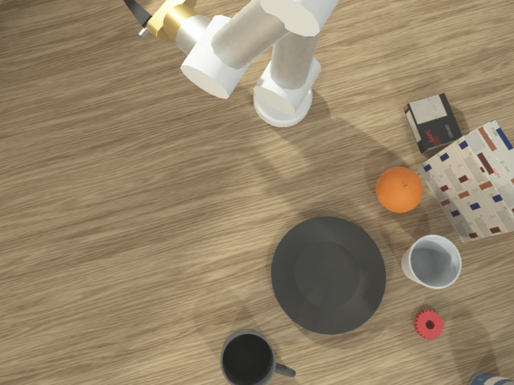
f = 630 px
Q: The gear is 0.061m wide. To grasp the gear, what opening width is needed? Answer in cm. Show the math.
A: True size = 6.1 cm (given)
No estimate is needed, so the answer is 6.1 cm.
